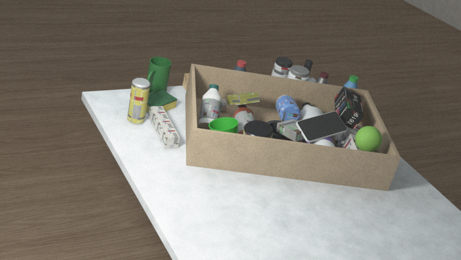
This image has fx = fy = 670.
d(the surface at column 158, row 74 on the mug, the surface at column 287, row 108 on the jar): 0.42m
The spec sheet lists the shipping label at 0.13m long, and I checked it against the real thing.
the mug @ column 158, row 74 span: 0.12m
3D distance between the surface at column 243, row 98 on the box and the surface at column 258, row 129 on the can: 0.16m
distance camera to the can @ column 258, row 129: 1.92m
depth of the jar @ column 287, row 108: 2.05m
